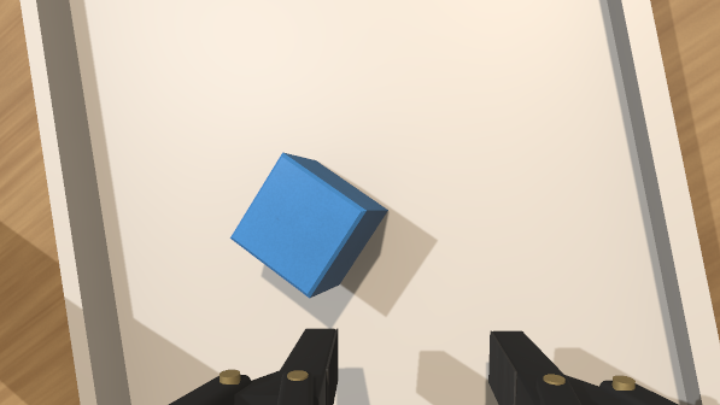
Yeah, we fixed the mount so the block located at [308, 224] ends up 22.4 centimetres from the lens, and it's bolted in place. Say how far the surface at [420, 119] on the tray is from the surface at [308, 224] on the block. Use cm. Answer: It comes to 7.5 centimetres.
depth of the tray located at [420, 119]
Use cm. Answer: It's 25.6 centimetres away.
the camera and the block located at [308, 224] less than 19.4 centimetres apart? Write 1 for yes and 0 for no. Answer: 0
